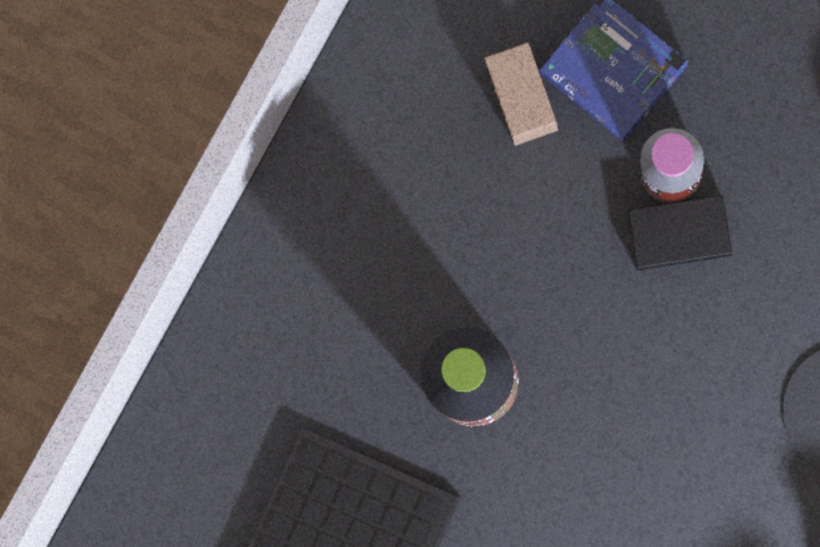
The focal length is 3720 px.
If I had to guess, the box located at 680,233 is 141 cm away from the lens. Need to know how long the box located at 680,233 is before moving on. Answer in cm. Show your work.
Depth ≈ 277.2 cm
Edge pixels: (633, 240), (728, 225)
Size in the image = √((728 − 633)² + (240 − 225)²) = 96 px
Real size = depth × size in the image ÷ focal length = 277.2 × 96 ÷ 3720 = 7.2 cm
